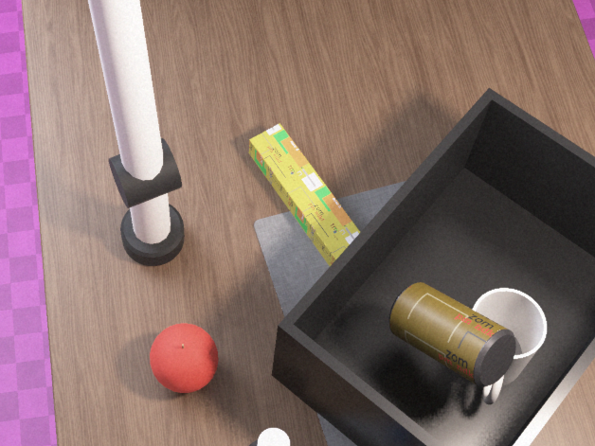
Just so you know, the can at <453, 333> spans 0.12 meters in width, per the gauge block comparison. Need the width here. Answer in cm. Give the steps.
Real size ≈ 12.0 cm (as stated)
No estimate is needed, so the answer is 12.0 cm.
